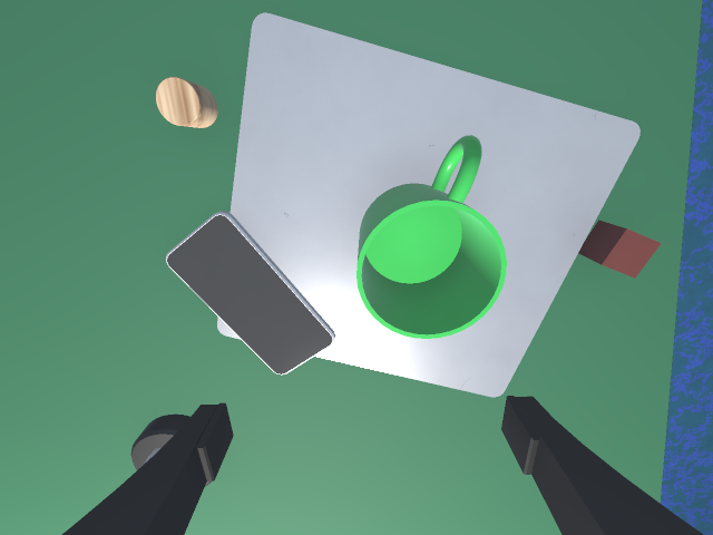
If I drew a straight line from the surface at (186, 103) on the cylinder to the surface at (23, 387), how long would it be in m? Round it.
I get 0.35 m.
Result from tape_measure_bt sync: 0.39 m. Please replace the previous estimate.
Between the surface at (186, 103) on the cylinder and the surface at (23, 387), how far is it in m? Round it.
It's 0.39 m, as stated.
